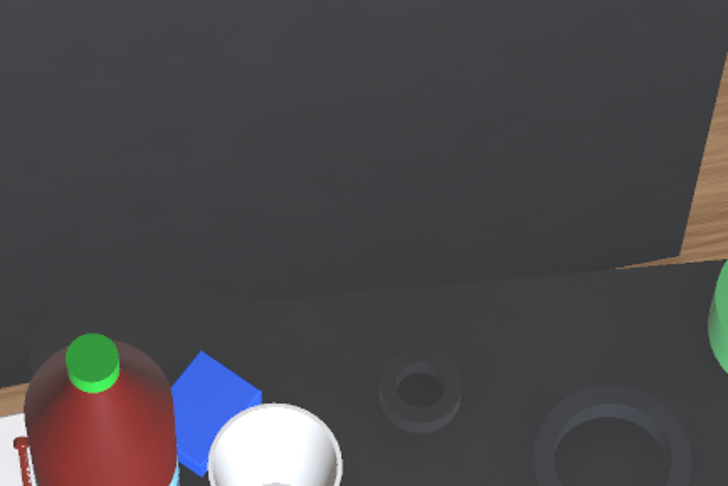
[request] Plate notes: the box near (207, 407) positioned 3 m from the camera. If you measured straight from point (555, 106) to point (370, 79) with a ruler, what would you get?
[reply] 0.23 m.
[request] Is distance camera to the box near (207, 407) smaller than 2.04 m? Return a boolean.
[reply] False
